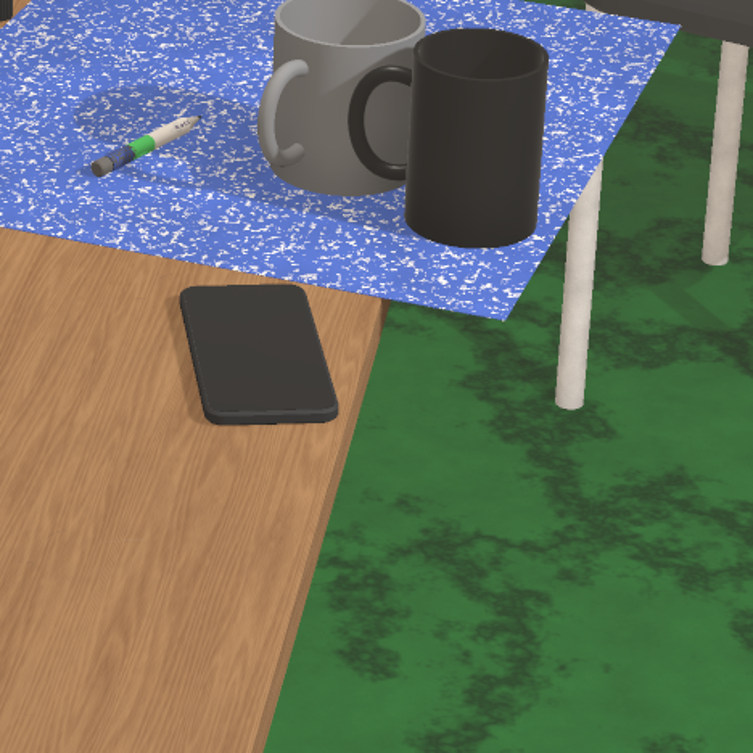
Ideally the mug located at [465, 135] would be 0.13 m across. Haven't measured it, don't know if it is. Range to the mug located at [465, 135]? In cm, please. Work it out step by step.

True span ≈ 11.4 cm
Opposite edges: (348, 128), (541, 143)
Apparent span = sqrt((541 - 348)^2 + (143 - 128)^2) = 194 px
Focal length ≈ 3370 px
Depth = focal length * true span / apparent span = 3370 * 11.4 / 194 = 198.0 cm
